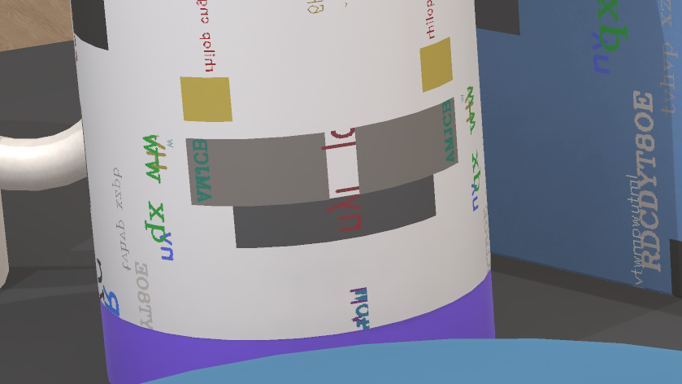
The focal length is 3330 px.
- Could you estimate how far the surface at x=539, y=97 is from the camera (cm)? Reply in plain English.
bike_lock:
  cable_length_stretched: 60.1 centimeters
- The camera is 61.7 centimetres from the surface at x=539, y=97.
